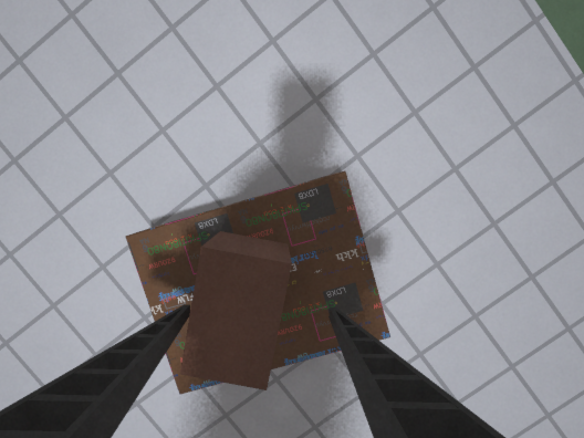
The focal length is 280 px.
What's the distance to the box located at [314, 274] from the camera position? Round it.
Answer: approximately 18 centimetres
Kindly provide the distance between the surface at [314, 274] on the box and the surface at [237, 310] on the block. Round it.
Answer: approximately 6 centimetres
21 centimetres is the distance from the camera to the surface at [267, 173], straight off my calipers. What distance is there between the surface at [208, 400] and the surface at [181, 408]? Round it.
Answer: approximately 2 centimetres
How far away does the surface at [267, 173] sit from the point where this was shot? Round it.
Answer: 21 centimetres
